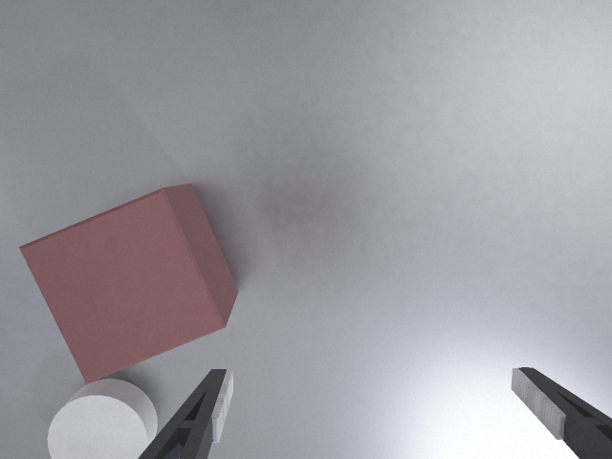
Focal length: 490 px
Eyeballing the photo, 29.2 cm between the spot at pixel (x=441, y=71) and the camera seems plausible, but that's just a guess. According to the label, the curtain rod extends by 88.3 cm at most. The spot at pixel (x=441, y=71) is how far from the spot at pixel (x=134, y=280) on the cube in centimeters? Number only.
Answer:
15.4
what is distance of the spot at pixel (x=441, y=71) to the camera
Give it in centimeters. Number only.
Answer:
21.5
